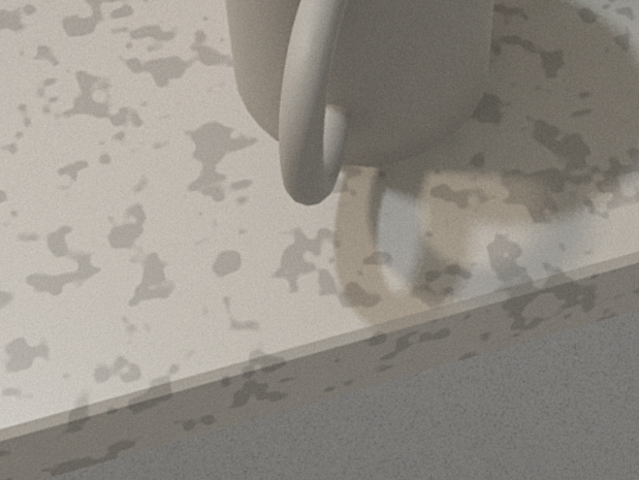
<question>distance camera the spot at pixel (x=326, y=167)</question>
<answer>Approx. 41.1 cm.</answer>
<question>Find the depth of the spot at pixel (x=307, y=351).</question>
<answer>Approx. 42 cm.</answer>
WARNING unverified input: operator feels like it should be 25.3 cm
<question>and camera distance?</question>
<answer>Approx. 42 cm.</answer>
